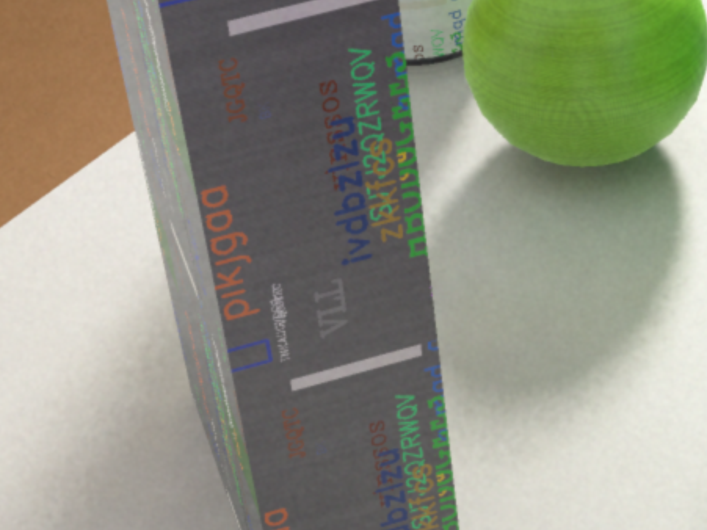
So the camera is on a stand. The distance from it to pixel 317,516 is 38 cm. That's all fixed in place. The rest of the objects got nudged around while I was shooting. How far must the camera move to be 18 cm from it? 20 cm.
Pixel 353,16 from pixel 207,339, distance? Around 9.1 cm.
